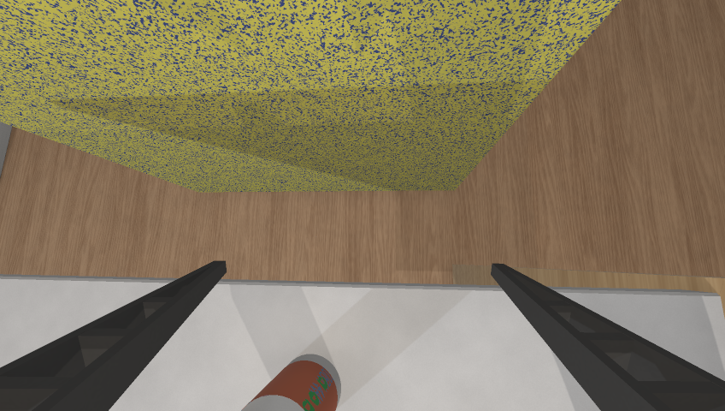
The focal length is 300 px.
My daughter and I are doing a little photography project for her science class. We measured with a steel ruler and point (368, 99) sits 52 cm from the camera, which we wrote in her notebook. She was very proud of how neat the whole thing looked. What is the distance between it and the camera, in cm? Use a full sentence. Point (368, 99) has a depth from the camera of 52 cm.
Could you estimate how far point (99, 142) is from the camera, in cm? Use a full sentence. Point (99, 142) has a depth from the camera of 73.4 cm.
